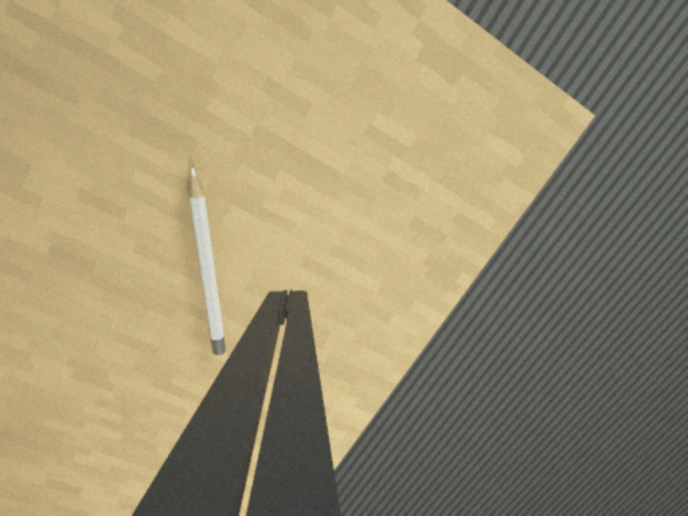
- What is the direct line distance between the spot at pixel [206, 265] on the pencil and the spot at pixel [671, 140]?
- 1.174 m
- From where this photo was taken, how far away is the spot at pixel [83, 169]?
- 0.251 m
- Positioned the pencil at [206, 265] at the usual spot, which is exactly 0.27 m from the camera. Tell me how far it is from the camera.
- 0.27 m
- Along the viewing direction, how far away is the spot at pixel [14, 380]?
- 0.301 m
